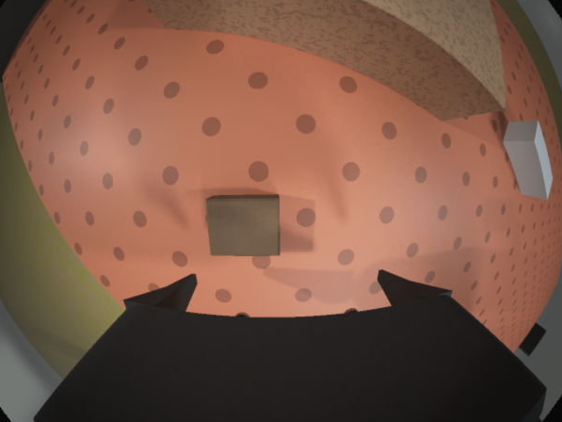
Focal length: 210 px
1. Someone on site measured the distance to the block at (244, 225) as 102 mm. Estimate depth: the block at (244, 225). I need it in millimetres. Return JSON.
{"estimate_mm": 102}
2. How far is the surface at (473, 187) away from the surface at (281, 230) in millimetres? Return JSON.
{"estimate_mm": 159}
